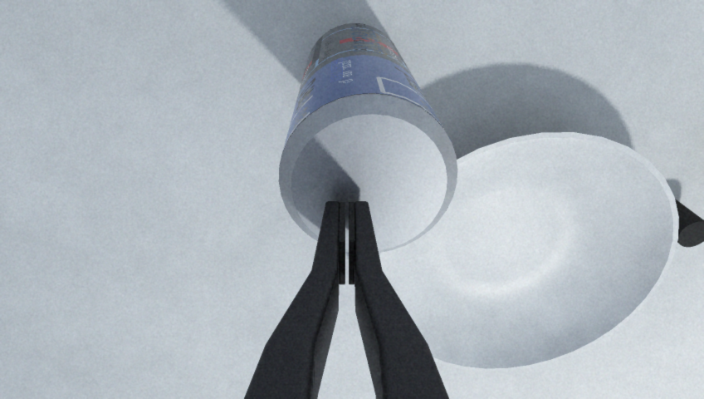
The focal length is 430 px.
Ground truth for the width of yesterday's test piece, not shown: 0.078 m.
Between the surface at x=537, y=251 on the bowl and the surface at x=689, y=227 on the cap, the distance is 0.089 m.
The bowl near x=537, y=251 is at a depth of 0.301 m.
